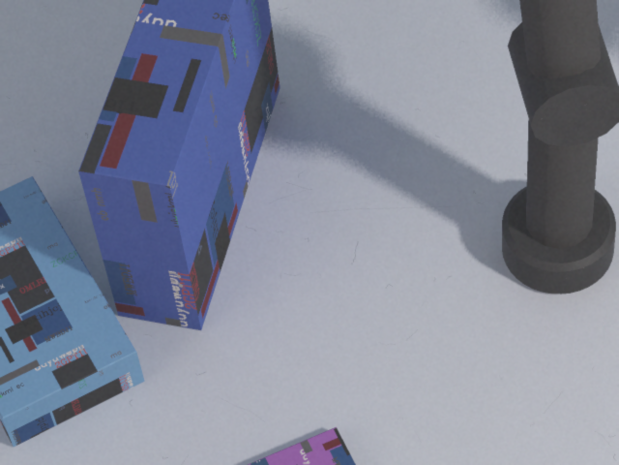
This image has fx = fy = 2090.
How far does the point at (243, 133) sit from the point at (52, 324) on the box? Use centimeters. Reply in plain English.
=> Straight line: 19 cm.
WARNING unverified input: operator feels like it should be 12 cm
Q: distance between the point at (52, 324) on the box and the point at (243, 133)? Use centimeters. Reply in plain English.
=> roughly 19 cm
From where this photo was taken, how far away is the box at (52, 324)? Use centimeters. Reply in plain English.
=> The camera is 136 cm from the box at (52, 324).
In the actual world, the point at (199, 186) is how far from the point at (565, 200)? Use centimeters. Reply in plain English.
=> Approximately 23 cm.
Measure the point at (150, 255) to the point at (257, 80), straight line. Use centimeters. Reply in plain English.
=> ~17 cm
